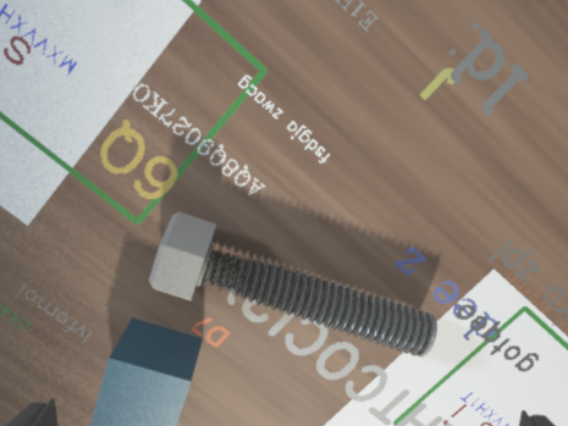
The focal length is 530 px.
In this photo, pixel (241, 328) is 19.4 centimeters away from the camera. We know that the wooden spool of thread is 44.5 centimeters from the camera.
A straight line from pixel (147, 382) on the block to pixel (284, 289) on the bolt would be 5.3 centimeters long.
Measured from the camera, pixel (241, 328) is 19.4 centimeters away.
